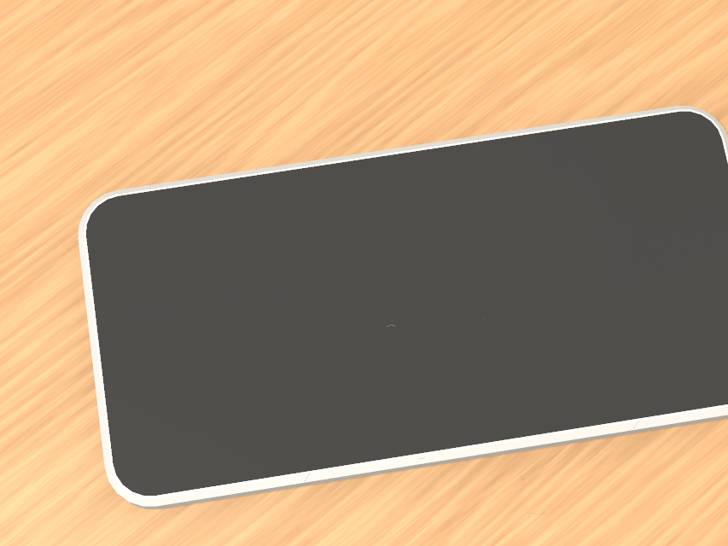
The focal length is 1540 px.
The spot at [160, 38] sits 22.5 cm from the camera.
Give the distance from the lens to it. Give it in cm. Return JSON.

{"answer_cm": 22.5}

